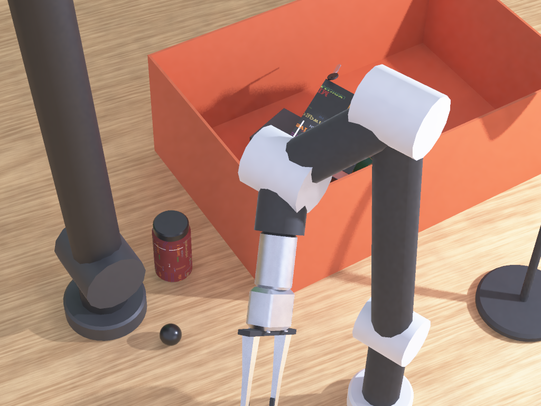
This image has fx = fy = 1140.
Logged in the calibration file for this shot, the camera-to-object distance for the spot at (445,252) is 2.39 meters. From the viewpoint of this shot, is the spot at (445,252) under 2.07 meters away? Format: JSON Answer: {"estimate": false}
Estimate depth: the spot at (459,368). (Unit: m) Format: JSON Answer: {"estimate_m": 2.19}
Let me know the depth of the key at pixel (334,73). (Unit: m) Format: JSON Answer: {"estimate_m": 2.48}
